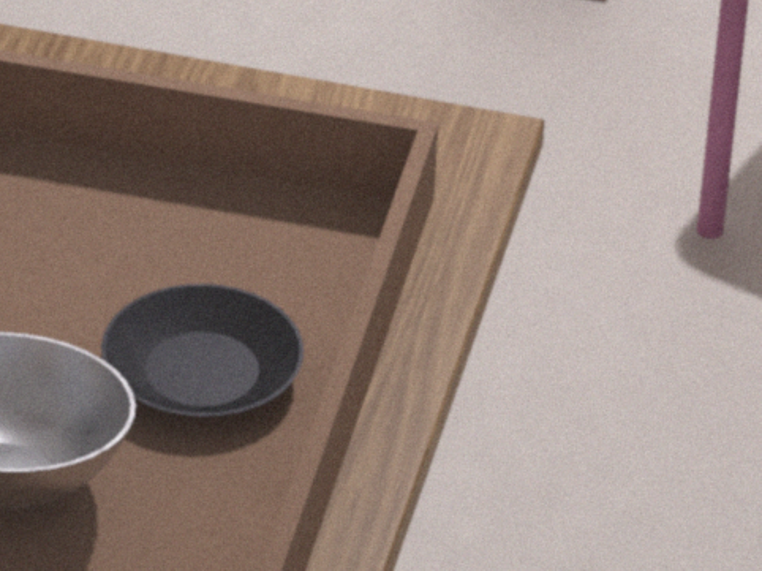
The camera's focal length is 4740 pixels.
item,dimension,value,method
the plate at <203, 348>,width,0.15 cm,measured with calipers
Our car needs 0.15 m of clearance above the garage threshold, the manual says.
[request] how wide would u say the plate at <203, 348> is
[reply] Roughly 0.15 m. The 0.15 cm figure must have the wrong number or unit.
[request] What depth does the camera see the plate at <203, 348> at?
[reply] Approx. 3.54 m
